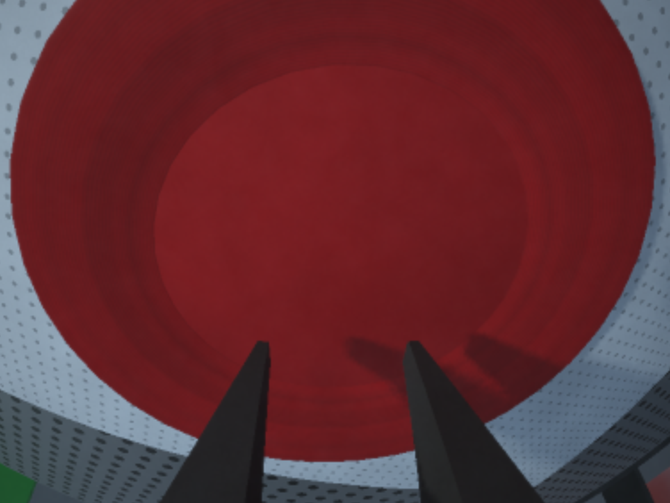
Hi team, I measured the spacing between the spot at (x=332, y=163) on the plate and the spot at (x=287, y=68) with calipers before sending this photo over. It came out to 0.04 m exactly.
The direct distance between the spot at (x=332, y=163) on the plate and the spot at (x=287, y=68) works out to 0.04 m.
